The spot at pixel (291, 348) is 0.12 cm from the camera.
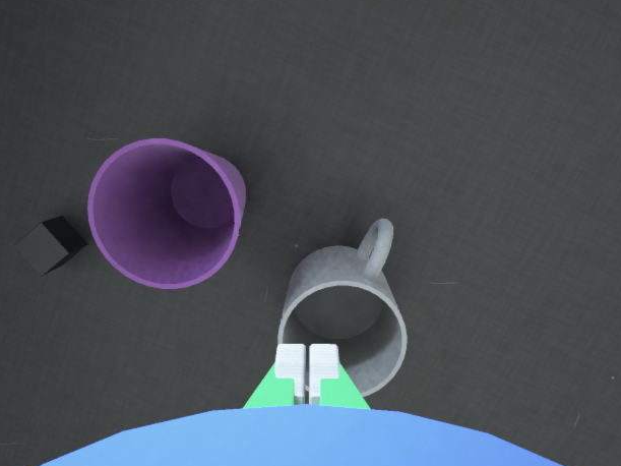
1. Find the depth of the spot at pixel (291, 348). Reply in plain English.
Roughly 0.12 m. The 0.12 cm figure must have the wrong number or unit.
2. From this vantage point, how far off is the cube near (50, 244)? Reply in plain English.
0.341 m.
